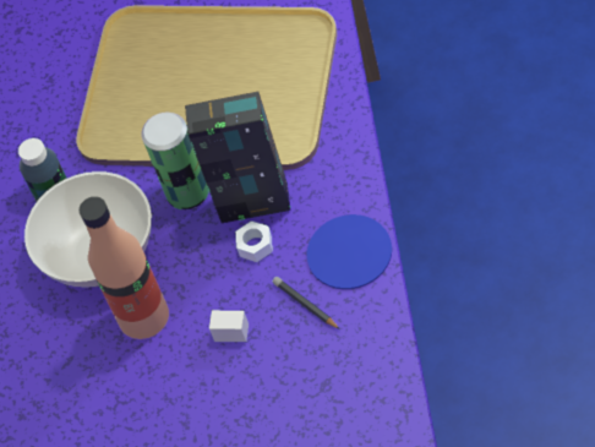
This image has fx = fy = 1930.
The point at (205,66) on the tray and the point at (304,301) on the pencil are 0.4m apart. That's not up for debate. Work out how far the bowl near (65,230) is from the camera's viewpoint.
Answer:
The camera is 2.4m from the bowl near (65,230).
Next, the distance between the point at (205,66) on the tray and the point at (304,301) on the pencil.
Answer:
The stated value is 0.4m.
